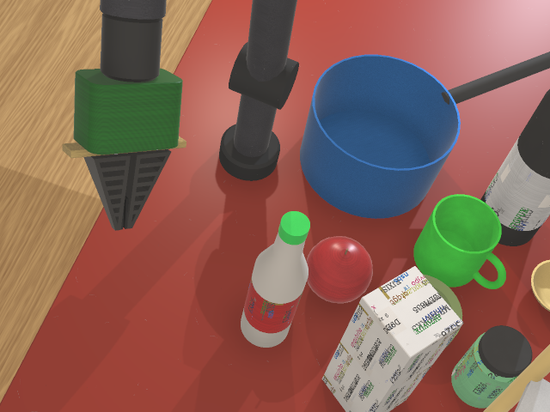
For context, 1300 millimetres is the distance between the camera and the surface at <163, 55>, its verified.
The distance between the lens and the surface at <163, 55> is 1300 millimetres.
